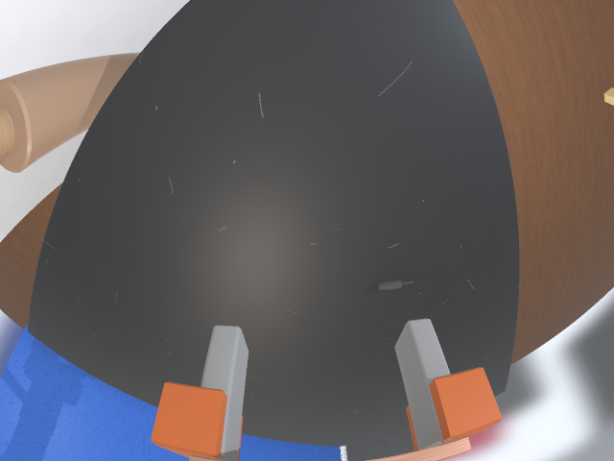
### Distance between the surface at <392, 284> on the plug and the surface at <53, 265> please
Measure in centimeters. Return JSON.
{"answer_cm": 40.7}

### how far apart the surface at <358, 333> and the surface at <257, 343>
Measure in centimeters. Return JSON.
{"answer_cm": 12.8}

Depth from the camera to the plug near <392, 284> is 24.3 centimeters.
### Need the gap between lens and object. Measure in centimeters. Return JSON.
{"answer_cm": 24.3}

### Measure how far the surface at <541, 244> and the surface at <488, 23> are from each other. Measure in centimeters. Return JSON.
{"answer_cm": 144.5}

